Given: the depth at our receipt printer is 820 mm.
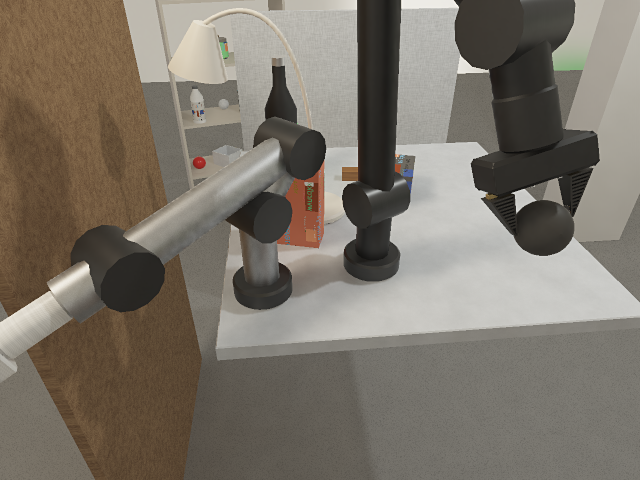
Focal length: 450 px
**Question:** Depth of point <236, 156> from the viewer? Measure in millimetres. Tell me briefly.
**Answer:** The range from the camera to point <236, 156> is 2579 mm.

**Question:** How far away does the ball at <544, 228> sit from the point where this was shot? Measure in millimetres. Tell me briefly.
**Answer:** The distance between the lens and the ball at <544, 228> is 506 mm.

